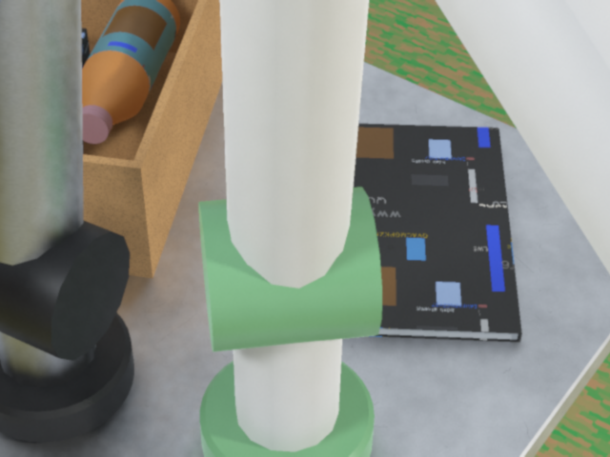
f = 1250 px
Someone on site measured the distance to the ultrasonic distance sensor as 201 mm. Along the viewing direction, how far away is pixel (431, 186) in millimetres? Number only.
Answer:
1073
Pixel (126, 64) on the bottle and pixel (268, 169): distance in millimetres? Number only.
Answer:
442
